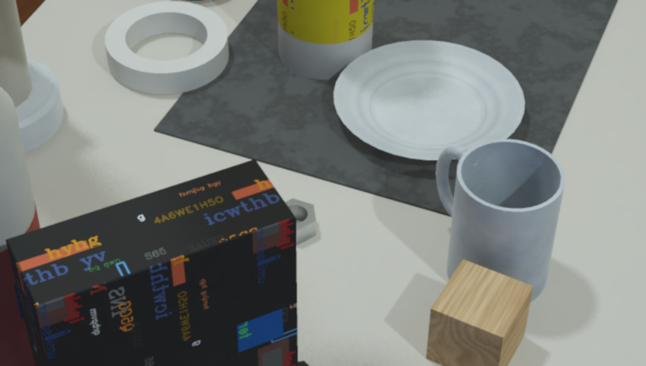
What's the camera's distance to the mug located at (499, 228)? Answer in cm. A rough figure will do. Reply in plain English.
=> Estimated at 89 cm.
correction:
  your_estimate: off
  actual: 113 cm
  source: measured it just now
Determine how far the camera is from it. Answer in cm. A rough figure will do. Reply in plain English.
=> No need to estimate: it's 113 cm.
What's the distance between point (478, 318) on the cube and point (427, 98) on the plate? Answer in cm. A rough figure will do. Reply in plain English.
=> 39 cm
